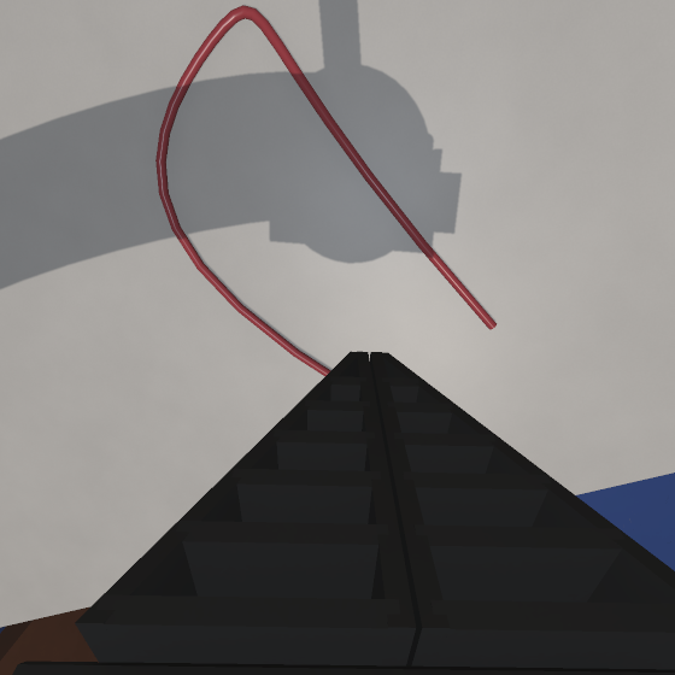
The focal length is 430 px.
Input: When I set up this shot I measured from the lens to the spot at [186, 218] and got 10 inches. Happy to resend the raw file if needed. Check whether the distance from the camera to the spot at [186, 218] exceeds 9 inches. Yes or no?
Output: Yes
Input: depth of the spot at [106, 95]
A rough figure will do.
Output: 9 inches
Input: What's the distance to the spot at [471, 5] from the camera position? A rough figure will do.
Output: 8 inches
